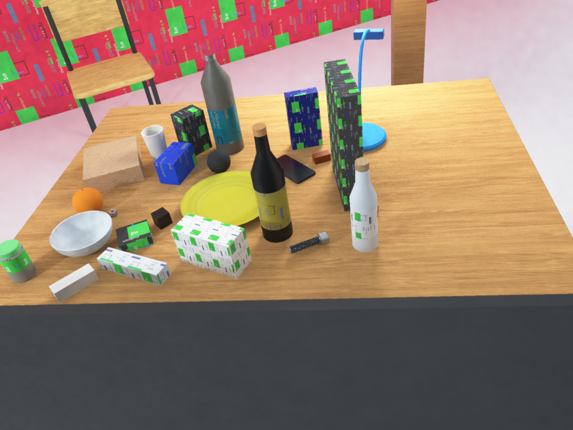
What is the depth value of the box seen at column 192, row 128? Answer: Roughly 1.57 metres.
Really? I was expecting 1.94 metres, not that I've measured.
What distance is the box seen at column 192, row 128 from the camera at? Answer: Roughly 1.57 metres.
